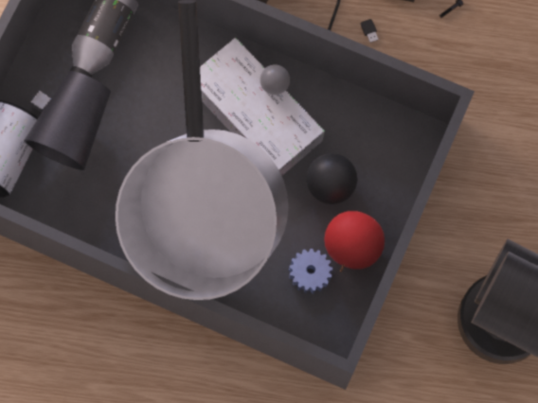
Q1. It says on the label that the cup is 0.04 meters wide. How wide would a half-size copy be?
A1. It works out to 0.02 meters.

